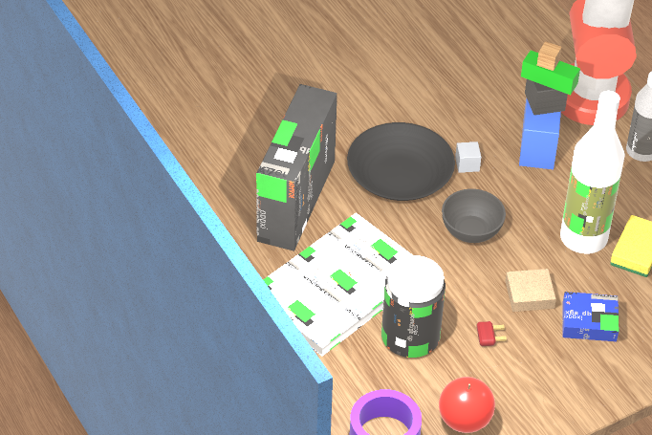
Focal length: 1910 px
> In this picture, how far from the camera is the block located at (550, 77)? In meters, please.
3.02
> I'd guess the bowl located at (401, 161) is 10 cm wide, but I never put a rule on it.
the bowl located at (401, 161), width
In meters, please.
0.17
